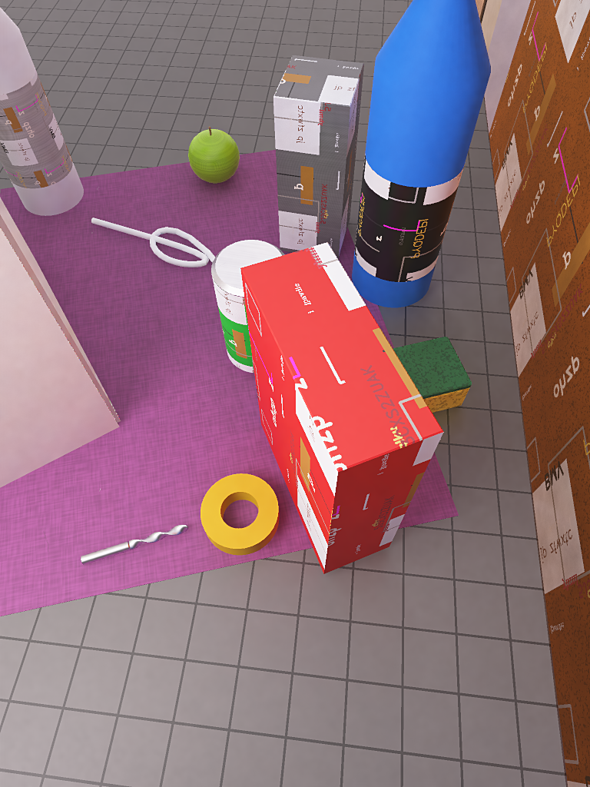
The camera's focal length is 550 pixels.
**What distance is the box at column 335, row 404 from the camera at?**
291 millimetres or so.

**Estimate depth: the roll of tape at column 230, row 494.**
Estimated at 467 millimetres.

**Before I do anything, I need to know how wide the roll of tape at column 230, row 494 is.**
roughly 64 millimetres

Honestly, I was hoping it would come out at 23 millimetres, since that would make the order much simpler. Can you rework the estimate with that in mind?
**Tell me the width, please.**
Probably around 64 millimetres.

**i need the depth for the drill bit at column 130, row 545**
Depth: 458 millimetres.

